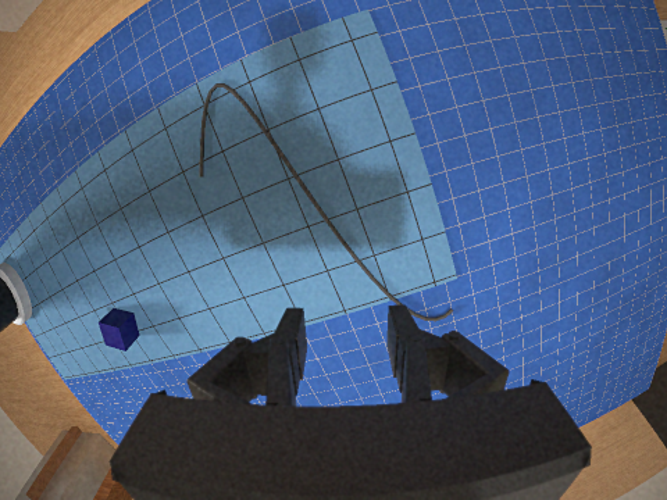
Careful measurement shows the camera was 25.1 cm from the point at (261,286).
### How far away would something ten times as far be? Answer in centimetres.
251 cm

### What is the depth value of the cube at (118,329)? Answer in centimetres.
24.9 cm

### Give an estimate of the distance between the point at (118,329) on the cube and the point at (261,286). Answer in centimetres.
14.8 cm

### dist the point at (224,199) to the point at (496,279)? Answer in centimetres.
21.8 cm

